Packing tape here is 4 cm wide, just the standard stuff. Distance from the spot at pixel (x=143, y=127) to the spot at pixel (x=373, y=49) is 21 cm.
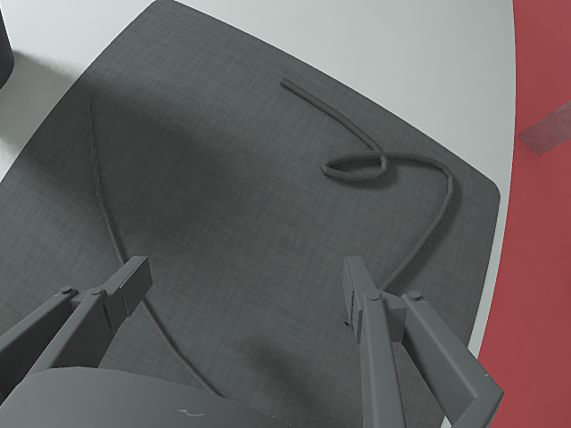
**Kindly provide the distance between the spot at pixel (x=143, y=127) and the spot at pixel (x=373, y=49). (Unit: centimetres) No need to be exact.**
21 cm

